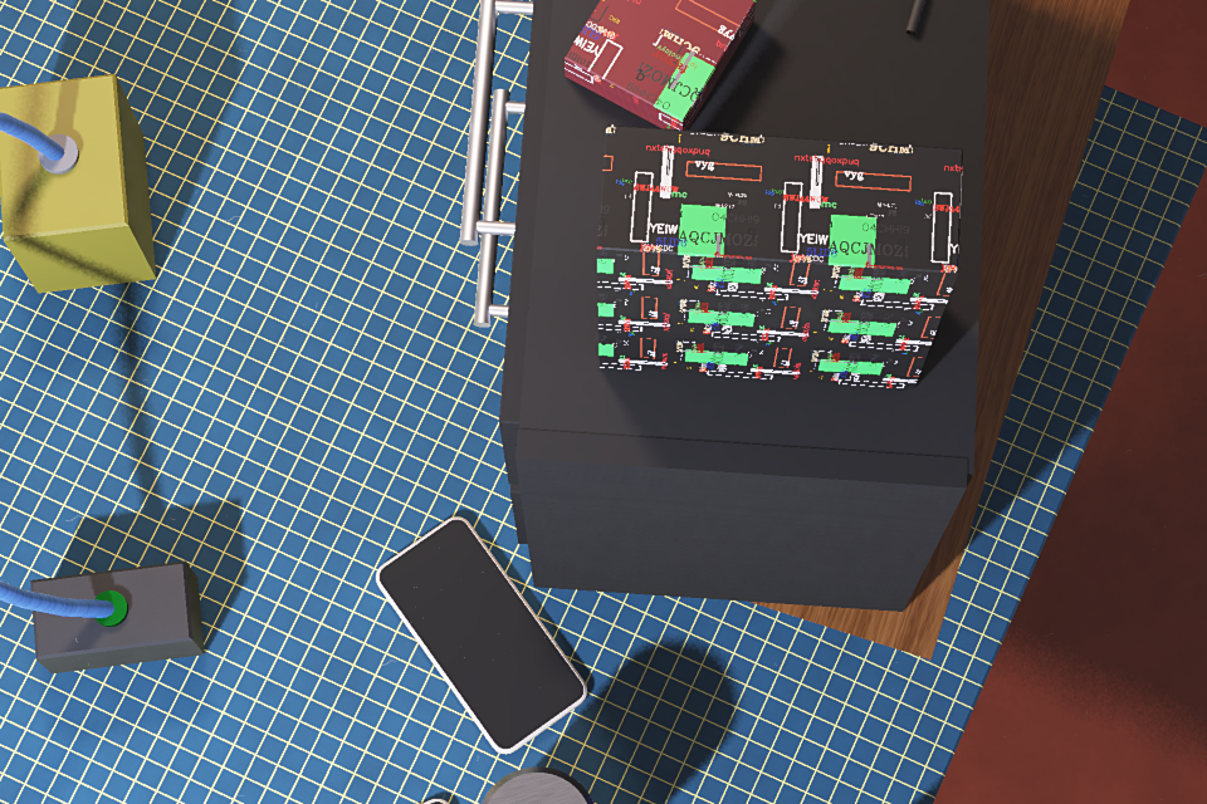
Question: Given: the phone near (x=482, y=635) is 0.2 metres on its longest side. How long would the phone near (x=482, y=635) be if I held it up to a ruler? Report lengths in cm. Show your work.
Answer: Physical size ≈ 20.0 cm (given)
No estimate is needed, so the answer is 20.0 cm.
